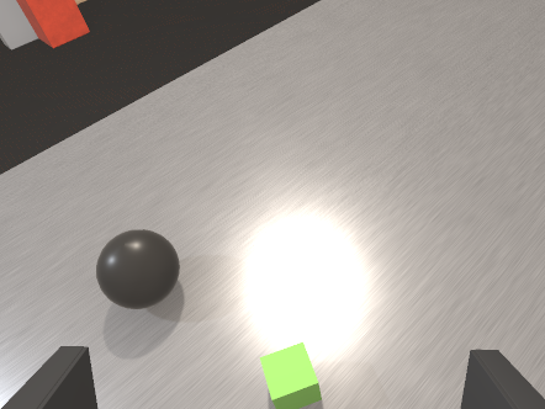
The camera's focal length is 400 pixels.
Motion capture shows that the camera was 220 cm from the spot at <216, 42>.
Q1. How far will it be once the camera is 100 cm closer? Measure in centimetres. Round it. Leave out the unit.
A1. 120

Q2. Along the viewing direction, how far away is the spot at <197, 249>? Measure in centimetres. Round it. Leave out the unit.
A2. 34

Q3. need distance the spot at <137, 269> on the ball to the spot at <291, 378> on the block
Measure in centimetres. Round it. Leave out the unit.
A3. 12

